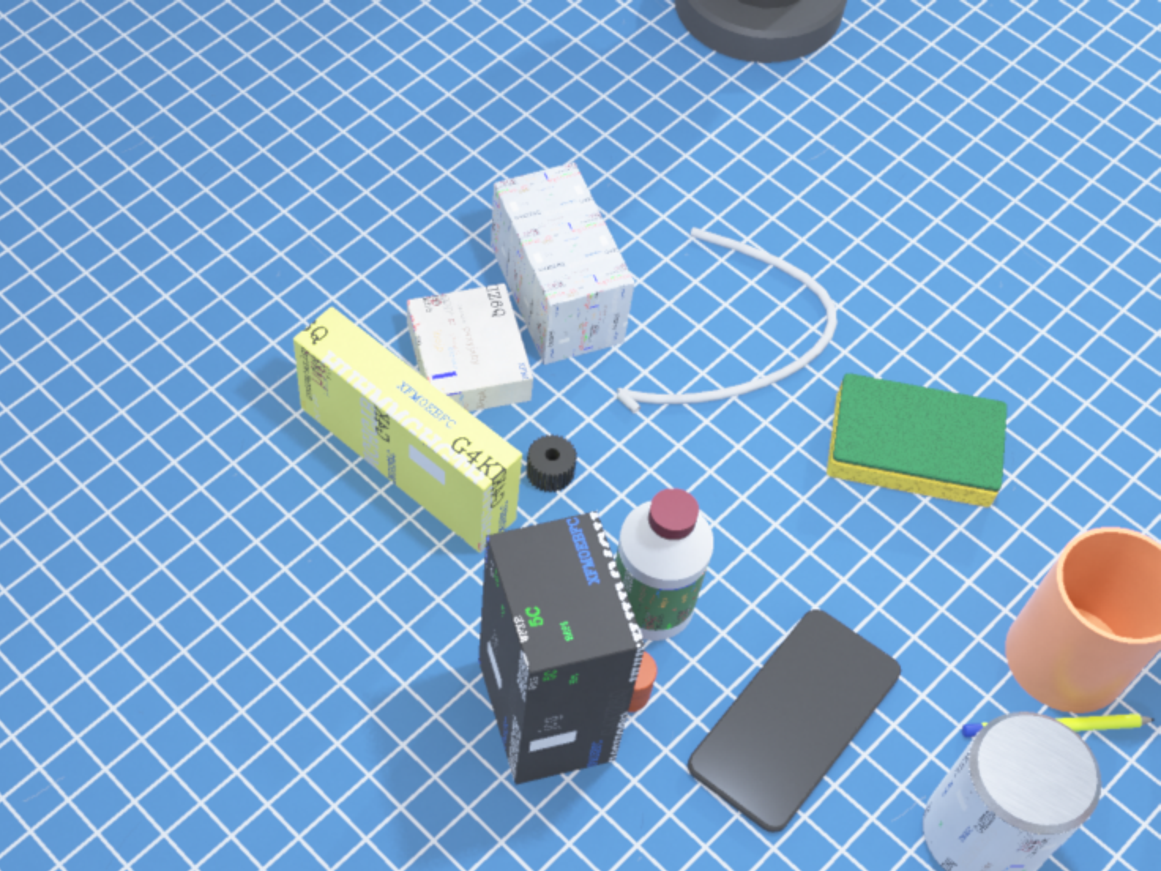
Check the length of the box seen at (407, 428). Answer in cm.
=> 19cm
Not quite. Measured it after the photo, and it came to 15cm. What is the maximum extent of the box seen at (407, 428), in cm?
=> 15cm
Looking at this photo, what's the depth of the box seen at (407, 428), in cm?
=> 85cm
